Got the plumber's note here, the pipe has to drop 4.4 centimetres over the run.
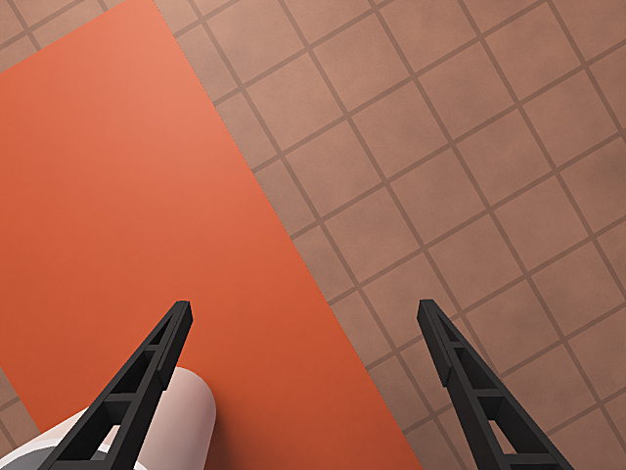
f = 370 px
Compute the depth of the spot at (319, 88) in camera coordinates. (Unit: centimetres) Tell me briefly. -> Approximately 24.7 centimetres.
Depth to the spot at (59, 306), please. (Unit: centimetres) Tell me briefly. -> 24.9 centimetres, roughly.
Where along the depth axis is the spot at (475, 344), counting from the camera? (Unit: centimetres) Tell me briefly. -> Roughly 25.3 centimetres.
